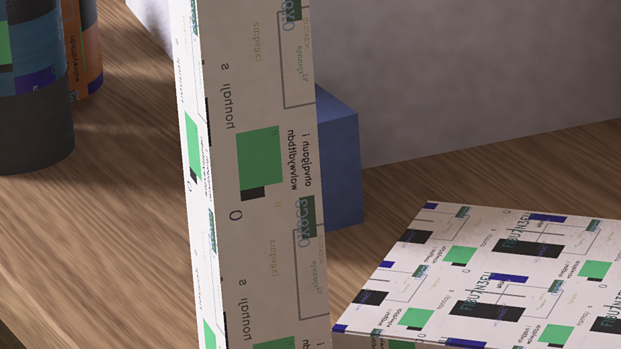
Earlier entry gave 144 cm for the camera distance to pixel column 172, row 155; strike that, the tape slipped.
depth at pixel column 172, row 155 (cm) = 126
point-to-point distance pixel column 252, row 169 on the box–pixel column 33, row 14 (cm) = 27
